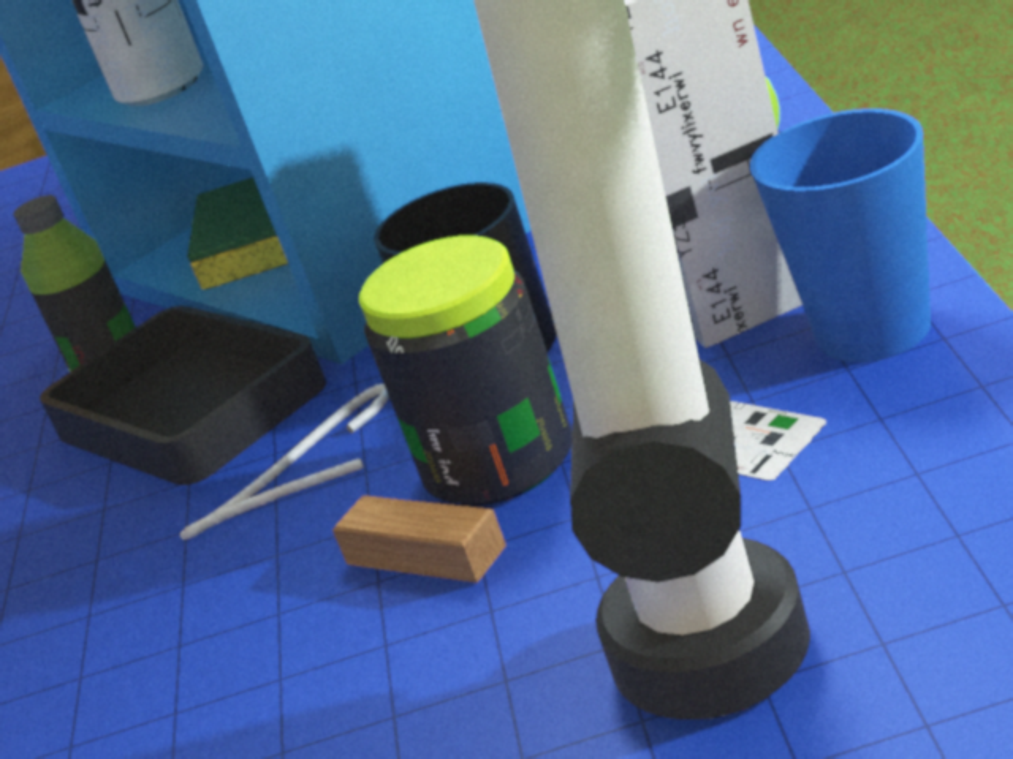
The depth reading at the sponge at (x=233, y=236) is 119.7 centimetres.
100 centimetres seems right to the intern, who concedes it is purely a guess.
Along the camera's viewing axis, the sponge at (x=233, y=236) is 119.7 centimetres out.
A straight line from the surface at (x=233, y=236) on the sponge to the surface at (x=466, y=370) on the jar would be 39.8 centimetres long.
